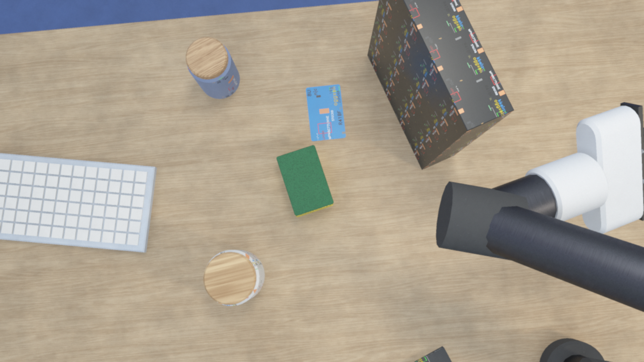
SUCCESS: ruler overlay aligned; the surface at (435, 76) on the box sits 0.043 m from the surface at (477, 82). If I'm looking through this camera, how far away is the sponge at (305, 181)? The depth is 0.793 m.
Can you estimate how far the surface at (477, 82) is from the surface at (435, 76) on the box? Straight line: 0.043 m.
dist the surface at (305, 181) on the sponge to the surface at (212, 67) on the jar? I get 0.193 m.
